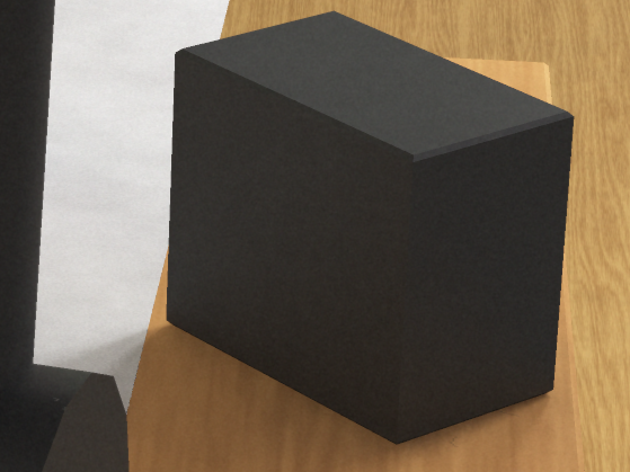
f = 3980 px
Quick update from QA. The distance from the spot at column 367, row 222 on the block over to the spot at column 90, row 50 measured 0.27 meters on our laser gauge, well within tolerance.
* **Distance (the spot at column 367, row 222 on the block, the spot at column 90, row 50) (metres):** 0.27
